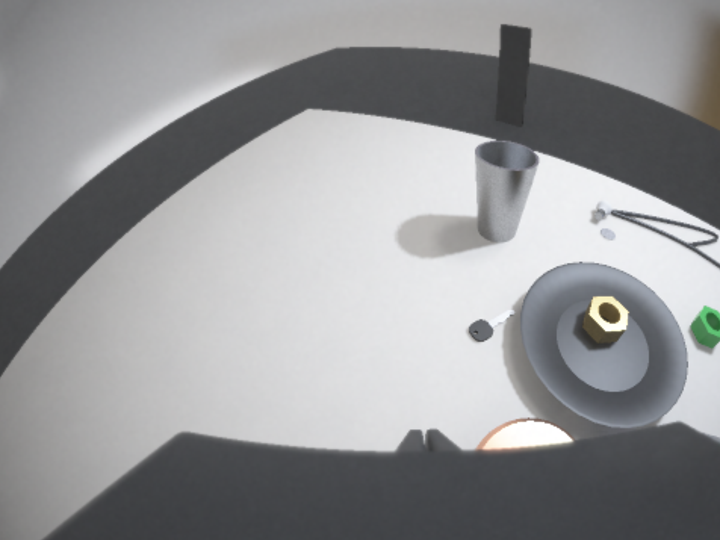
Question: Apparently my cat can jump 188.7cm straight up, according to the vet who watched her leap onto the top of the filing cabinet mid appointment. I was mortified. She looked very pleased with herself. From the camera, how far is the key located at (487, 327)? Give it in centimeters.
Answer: The key located at (487, 327) sits about 28.6cm away.

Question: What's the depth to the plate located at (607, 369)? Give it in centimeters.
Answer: About 23.2cm.

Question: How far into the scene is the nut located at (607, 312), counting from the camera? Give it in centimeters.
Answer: Close to 26.2cm.

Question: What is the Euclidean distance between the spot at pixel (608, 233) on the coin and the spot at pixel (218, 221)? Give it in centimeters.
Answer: It's about 53.4cm.

